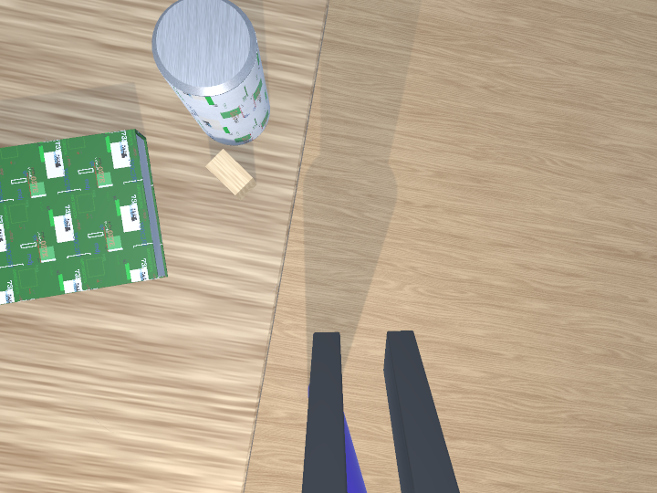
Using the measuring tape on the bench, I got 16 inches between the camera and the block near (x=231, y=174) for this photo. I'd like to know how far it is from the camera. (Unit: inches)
16 inches
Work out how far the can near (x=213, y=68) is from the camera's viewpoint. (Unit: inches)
12 inches
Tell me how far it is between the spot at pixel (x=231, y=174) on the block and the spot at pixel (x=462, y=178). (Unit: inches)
51.5 inches
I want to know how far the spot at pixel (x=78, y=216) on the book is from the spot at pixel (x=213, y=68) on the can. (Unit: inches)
8.2 inches
